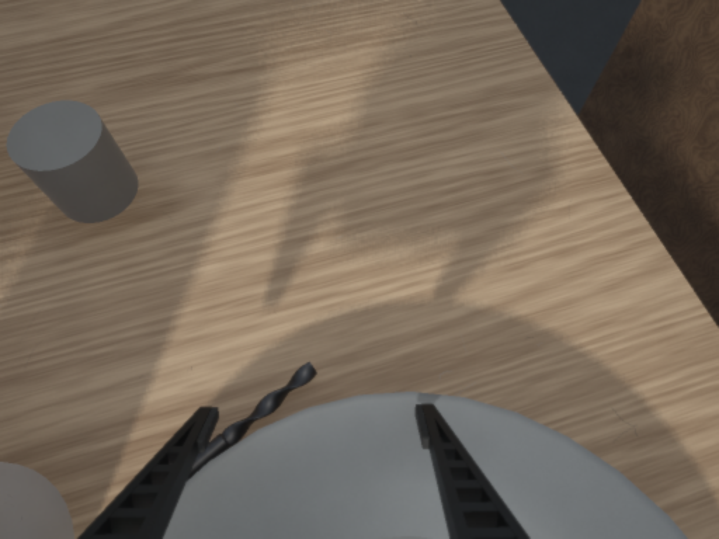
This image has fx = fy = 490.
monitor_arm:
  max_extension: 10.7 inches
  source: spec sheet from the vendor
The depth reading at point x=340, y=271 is 8.1 inches.
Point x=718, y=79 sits 21.4 inches from the camera.
